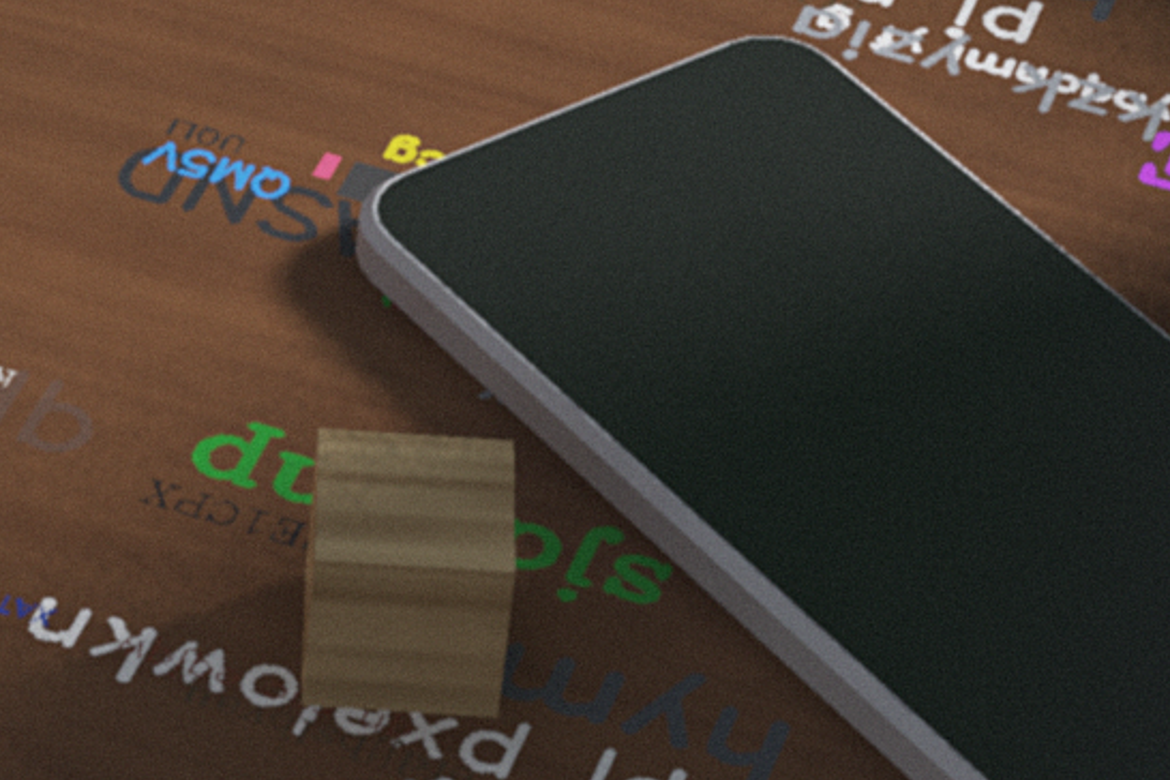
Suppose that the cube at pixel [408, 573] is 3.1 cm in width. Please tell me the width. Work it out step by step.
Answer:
Real span ≈ 3.1 cm, as given
No estimate is needed, so the answer is 3.1 cm.
